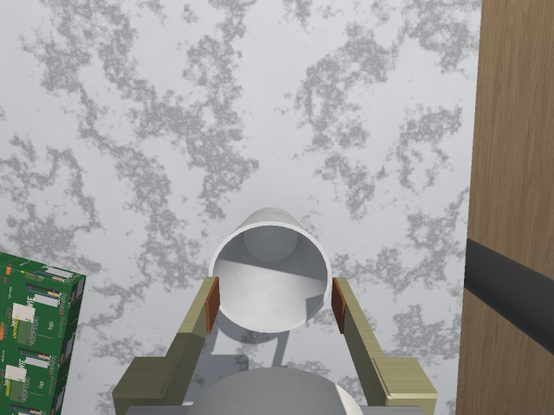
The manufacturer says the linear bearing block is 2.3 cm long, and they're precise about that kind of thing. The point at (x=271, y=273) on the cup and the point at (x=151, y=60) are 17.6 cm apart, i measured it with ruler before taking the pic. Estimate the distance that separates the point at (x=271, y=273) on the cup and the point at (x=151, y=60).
17.6 cm
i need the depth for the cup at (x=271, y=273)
20.4 cm
